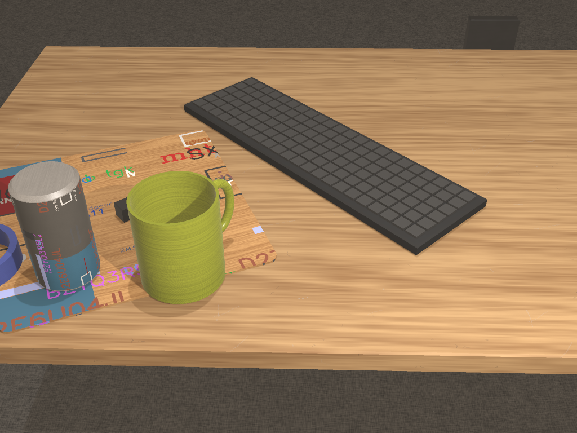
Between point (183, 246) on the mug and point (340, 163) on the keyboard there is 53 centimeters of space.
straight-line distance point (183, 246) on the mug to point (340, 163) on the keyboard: 53 centimeters
